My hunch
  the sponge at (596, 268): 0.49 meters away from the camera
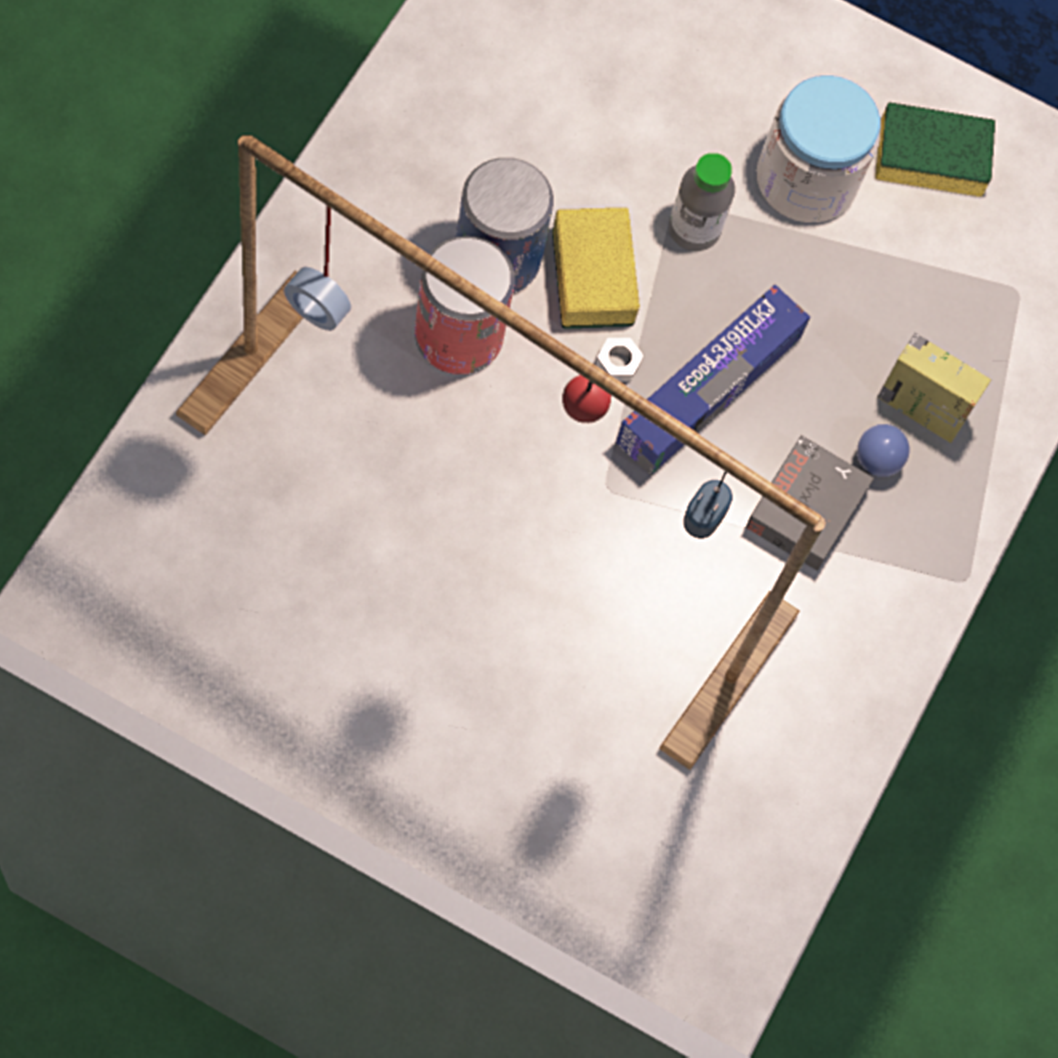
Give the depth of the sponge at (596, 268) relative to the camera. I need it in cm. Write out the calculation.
True size: about 10.2 cm
Edges: (589, 208), (601, 327)
Size in the image = sqrt((601 - 589)^2 + (327 - 208)^2) = 120 px
Focal length: about 2490 px
Distance = focal length * true size / size in the image = 2490 * 10.2 / 120 = 211.7 cm
